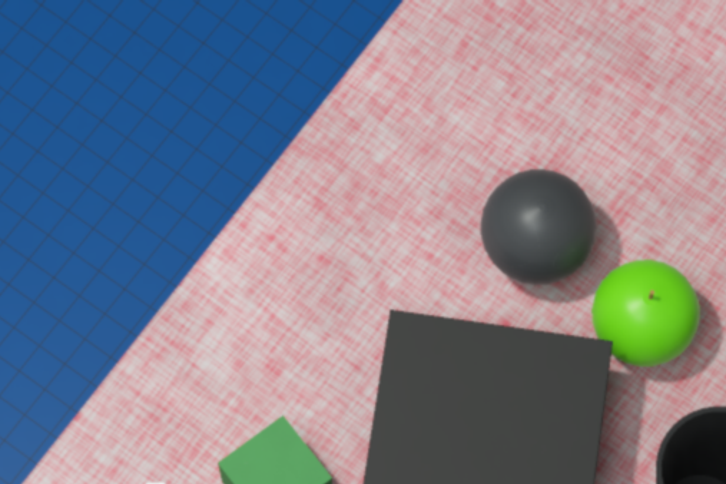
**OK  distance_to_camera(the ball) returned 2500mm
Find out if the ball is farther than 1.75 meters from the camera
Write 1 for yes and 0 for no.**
1

